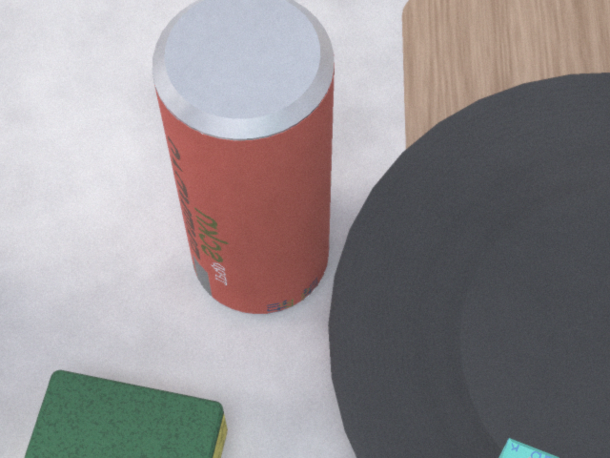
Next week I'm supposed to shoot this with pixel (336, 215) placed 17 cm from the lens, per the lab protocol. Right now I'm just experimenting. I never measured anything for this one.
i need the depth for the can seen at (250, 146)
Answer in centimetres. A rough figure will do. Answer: 32
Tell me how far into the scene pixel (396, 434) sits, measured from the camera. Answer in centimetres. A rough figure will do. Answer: 40
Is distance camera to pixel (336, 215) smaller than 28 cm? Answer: No
